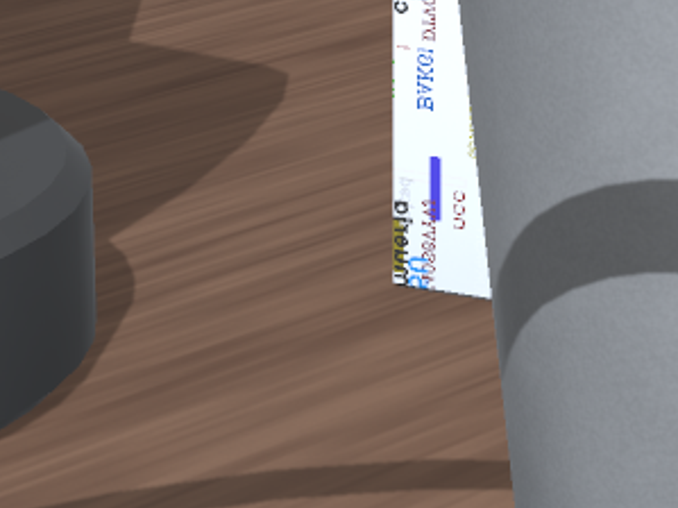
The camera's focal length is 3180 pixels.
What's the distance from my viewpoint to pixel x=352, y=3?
~29.7 inches
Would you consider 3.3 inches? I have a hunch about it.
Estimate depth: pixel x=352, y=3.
~29.7 inches
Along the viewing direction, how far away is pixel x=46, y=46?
~28.4 inches
